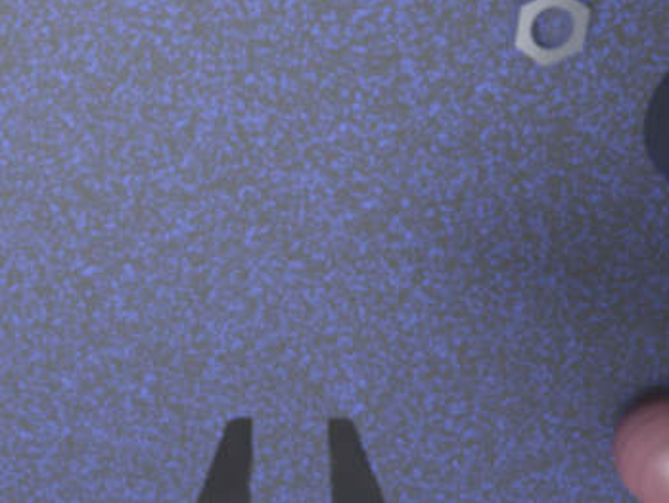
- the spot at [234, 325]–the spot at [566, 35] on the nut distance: 14.4 centimetres
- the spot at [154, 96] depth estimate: 22.8 centimetres
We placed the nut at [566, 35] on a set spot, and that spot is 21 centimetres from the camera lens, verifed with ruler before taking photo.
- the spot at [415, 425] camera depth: 27.4 centimetres
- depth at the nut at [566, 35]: 21 centimetres
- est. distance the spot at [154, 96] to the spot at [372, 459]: 15.2 centimetres
